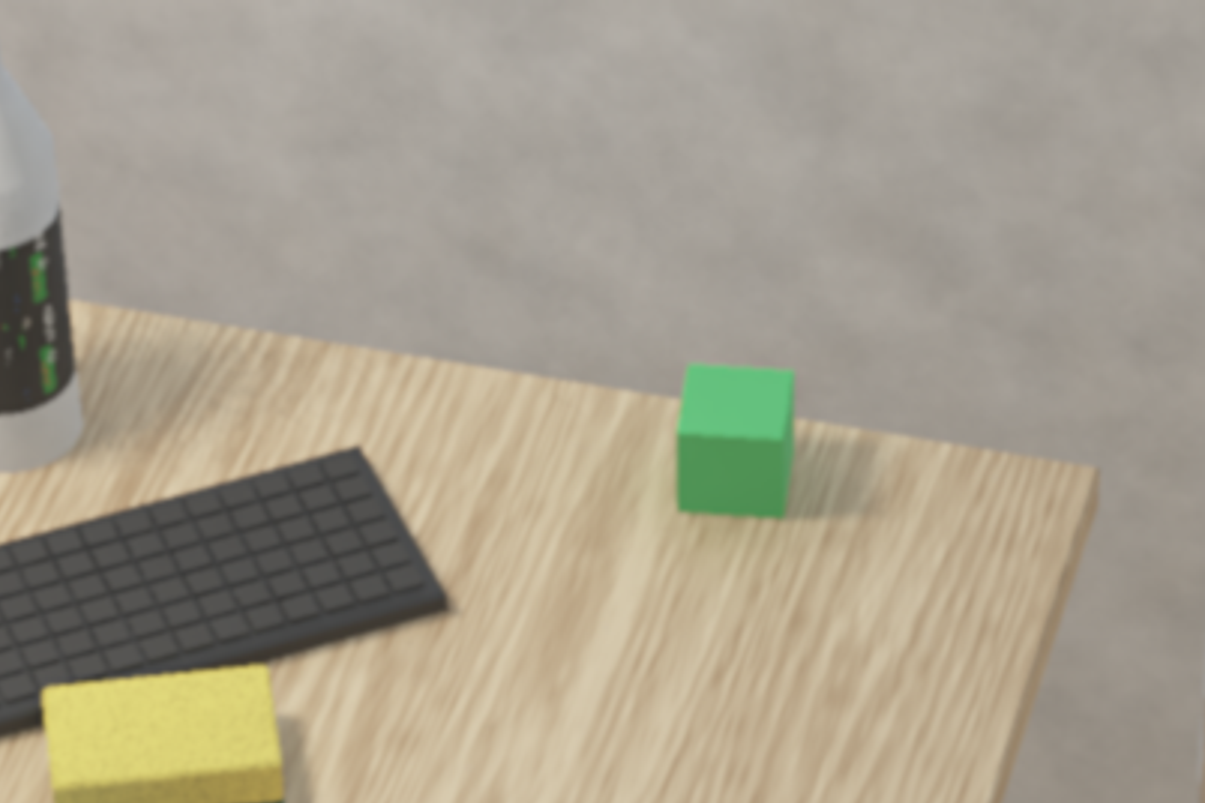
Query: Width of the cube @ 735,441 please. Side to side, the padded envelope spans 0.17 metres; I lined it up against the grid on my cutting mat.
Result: approx. 0.06 metres
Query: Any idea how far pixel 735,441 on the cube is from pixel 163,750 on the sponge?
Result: approx. 0.35 metres
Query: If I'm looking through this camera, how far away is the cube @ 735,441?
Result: approx. 3.07 metres
